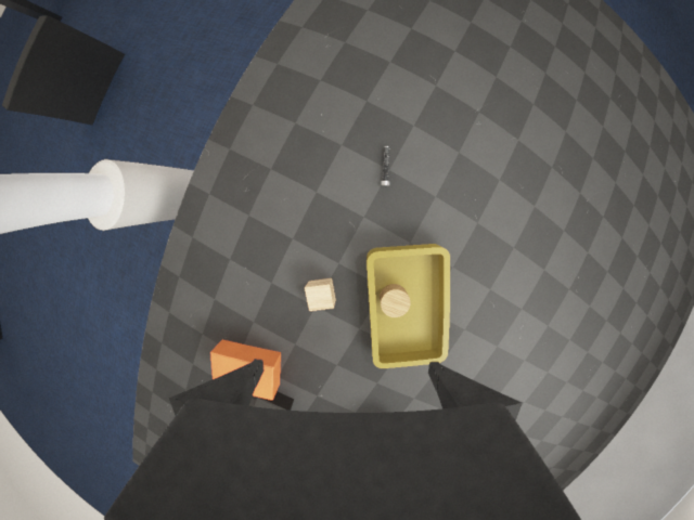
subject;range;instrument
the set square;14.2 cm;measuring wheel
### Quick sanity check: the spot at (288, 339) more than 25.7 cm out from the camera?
yes

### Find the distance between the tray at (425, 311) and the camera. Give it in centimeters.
approx. 29.9 cm

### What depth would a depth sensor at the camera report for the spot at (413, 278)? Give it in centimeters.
approx. 29.2 cm

